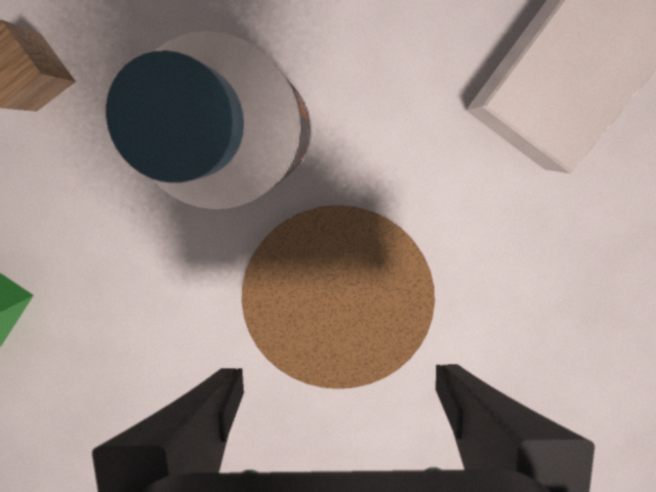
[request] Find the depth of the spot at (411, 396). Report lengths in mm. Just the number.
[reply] 249
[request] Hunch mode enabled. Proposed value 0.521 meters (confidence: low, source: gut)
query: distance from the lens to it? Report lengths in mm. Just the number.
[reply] 249
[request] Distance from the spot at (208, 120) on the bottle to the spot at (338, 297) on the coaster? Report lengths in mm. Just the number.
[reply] 144
